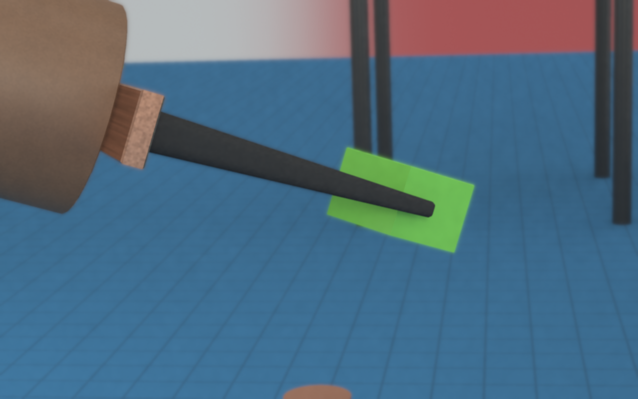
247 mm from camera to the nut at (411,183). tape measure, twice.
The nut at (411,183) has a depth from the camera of 247 mm.
